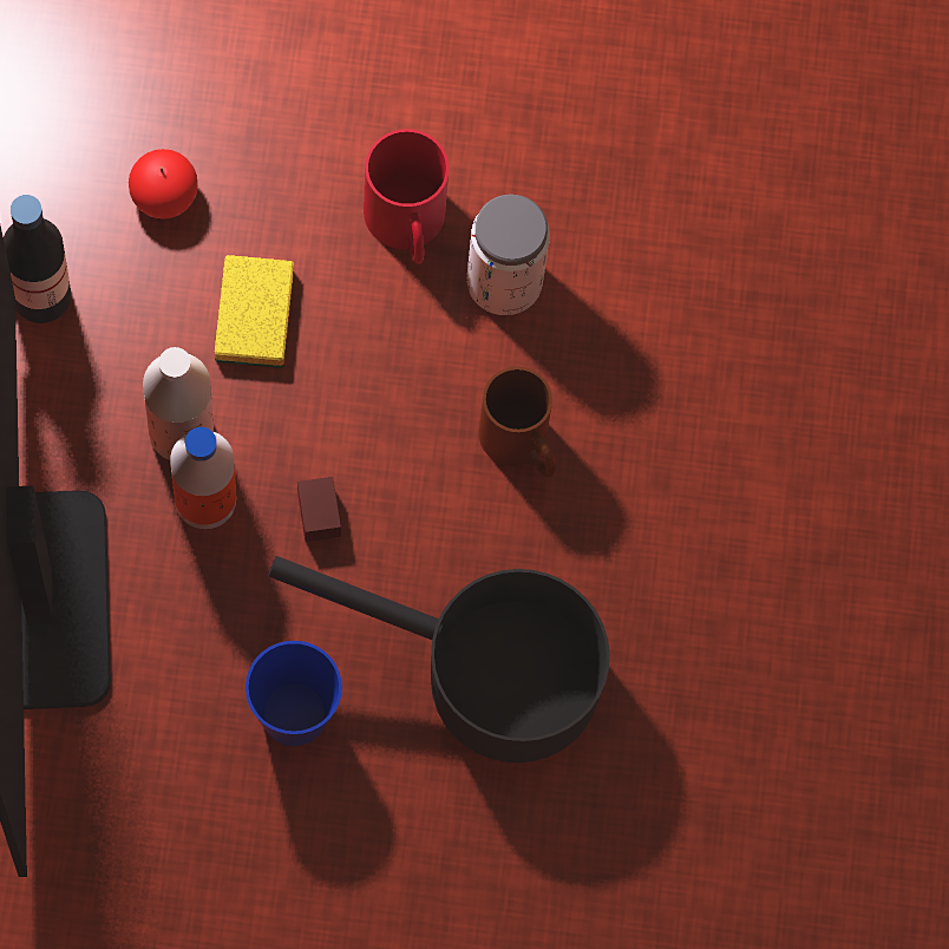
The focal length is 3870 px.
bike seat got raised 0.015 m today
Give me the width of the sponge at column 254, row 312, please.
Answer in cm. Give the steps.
Depth ≈ 388.0 cm
Edges: (220, 308), (288, 315)
Size in pixels = √((288 - 220)² + (315 - 308)²) = 68 px
Physical size = depth · size in pixels / focal length = 388.0 · 68 / 3870 = 6.8 cm
